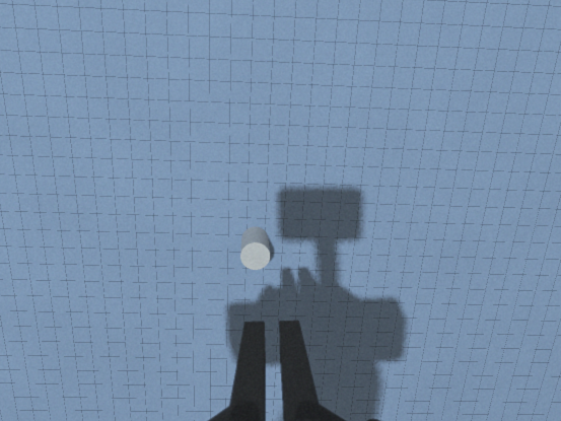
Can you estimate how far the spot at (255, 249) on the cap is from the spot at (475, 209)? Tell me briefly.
I'd say 162 millimeters.
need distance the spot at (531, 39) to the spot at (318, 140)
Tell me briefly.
About 148 millimeters apart.
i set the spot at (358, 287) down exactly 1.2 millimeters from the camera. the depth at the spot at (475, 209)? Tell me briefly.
The camera is 290 millimeters from the spot at (475, 209).
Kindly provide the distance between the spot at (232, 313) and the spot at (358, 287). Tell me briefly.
Straight line: 98 millimeters.
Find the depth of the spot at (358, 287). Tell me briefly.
1.2 millimeters can't be right. It looks like about 302 millimeters.
